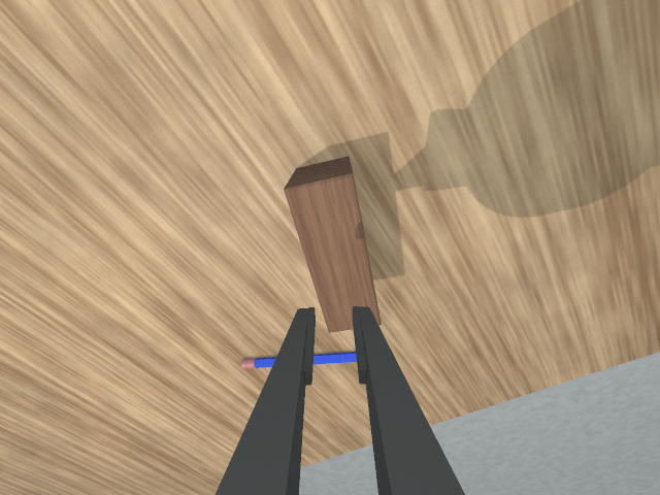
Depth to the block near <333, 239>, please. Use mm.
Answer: 149 mm
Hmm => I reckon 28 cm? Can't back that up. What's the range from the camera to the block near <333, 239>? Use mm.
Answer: 149 mm
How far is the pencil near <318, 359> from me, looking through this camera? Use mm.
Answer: 259 mm
